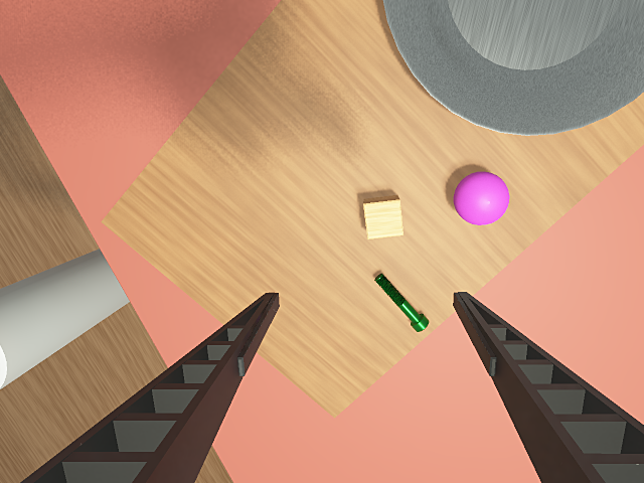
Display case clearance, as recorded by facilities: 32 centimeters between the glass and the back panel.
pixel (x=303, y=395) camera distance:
40 centimeters
